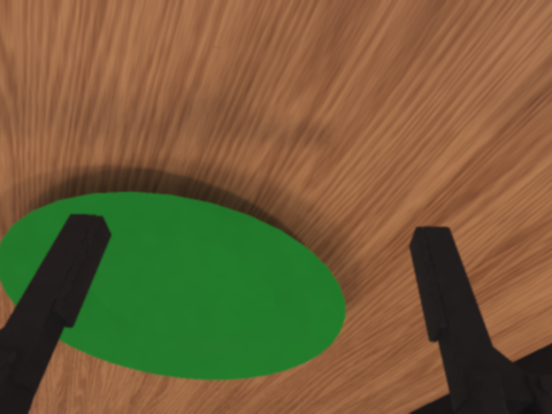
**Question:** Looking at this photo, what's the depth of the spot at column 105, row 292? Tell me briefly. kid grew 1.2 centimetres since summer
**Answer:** Close to 27 centimetres.

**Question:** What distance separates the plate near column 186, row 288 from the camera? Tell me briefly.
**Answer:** That's 26.1 centimetres.

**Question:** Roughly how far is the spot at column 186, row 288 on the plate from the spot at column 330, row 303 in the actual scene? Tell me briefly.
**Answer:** ~9 centimetres

